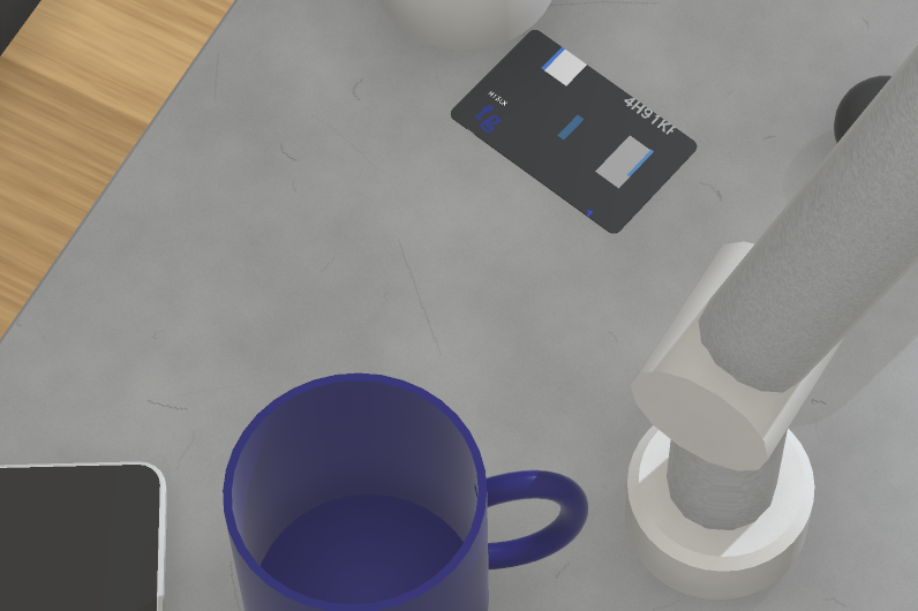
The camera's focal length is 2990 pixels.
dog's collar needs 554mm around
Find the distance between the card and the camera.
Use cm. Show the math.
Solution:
Actual size ≈ 8.5 cm
Opposite edges: (491, 70), (657, 191)
Size in pixels = √((657 − 491)² + (191 − 70)²) = 205 px
Depth = focal length × actual size ÷ size in pixels = 2990 × 8.5 ÷ 205 = 124.0 cm
